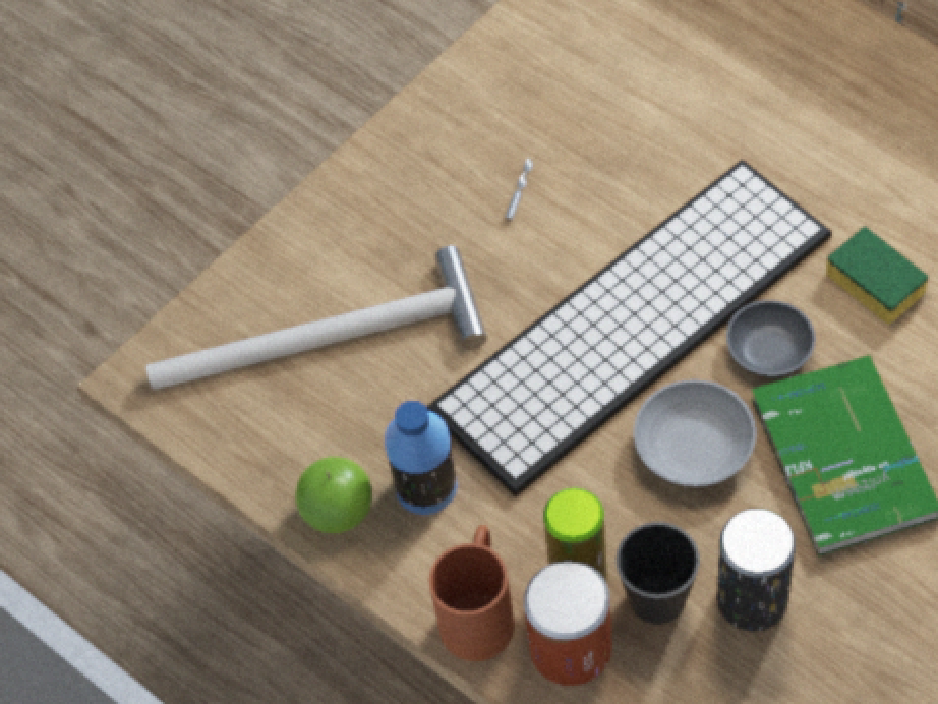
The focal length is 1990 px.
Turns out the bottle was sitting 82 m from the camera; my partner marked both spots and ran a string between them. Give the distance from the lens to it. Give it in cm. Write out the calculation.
82 m can't be right, so I'll go by the picture.
Real span ≈ 5.7 cm
Edge pixels: (389, 464), (450, 450)
Apparent span = √((450 - 389)² + (464 - 450)²) = 63 px
Distance from the camera = focal length · real span / apparent span = 1990 · 5.7 / 63 = 180.0 cm
